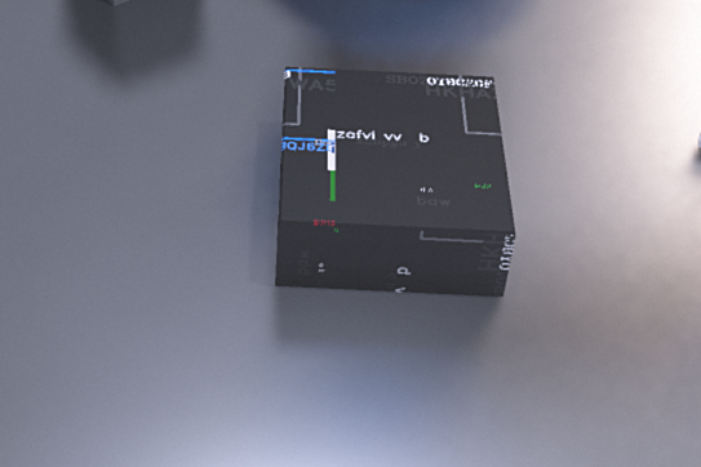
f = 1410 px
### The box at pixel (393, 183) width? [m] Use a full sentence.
Width-wise, the box at pixel (393, 183) comes in at 0.071 meters.

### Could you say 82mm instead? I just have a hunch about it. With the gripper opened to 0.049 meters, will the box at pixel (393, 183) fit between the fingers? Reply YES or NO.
NO

